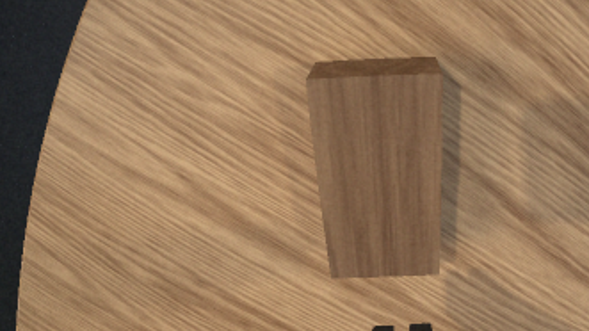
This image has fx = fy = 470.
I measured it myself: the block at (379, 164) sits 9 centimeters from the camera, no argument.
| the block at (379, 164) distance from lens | 9 centimeters. |
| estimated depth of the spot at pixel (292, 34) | 9 centimeters. |
